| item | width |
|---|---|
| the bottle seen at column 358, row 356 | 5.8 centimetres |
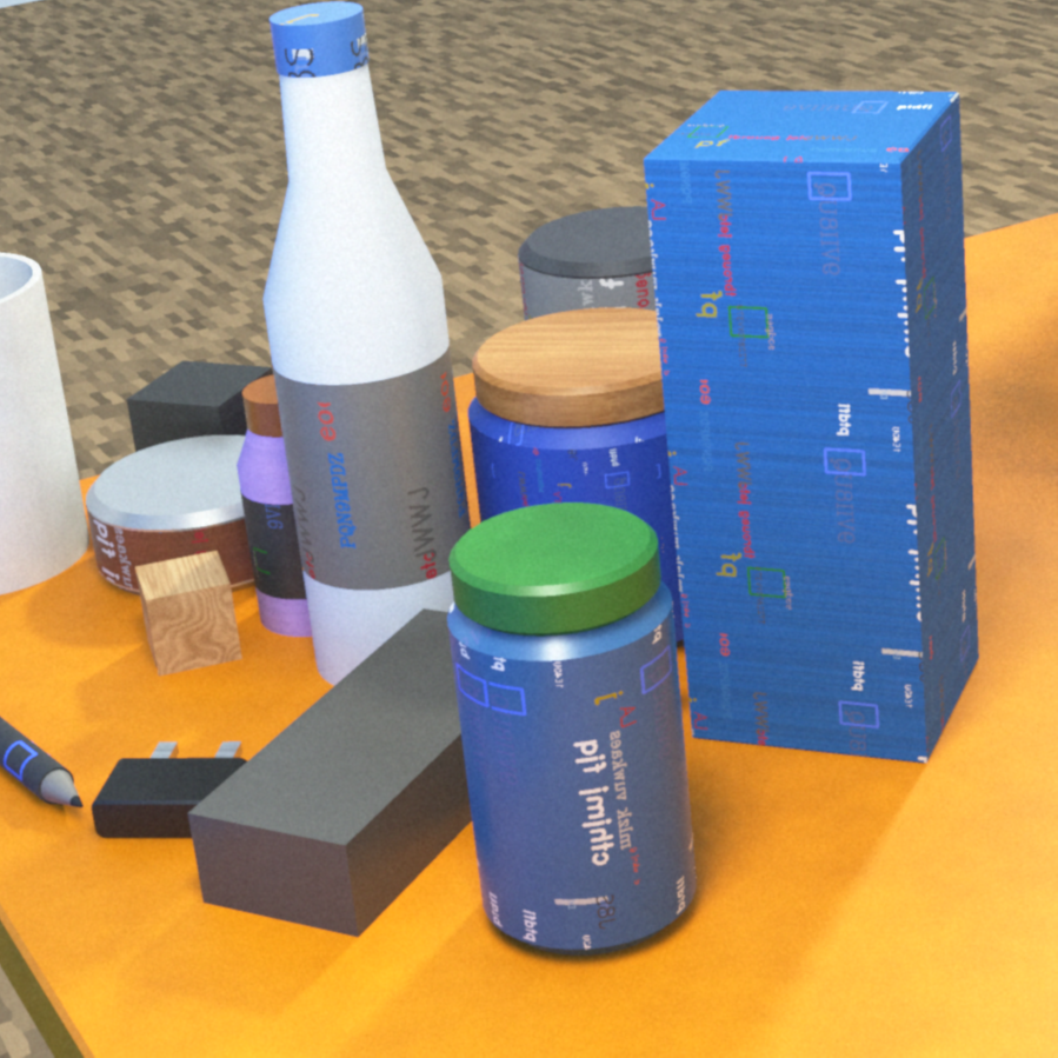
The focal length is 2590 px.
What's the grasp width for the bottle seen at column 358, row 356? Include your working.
Physical span = 5.8 cm (as stated)
There's nothing to calculate: the width is 5.8 cm.
